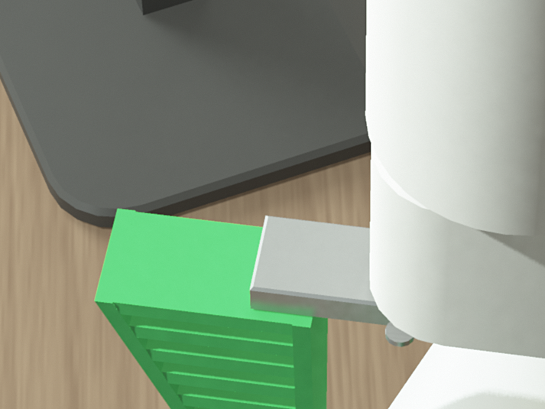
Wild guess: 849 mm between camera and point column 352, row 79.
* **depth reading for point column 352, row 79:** 1146 mm
